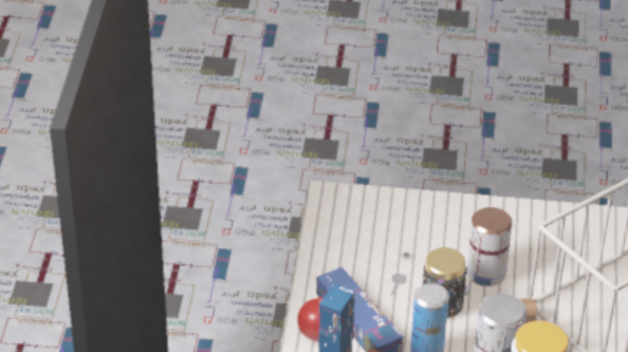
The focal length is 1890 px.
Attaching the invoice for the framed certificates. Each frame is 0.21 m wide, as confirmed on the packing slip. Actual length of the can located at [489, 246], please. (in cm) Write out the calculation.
Depth ≈ 303.9 cm
Edge pixels: (484, 286), (493, 208)
Span in the image = √((493 − 484)² + (286 − 208)²) = 79 px
Actual span = depth × span in the image ÷ focal length = 303.9 × 79 ÷ 1890 = 12.7 cm
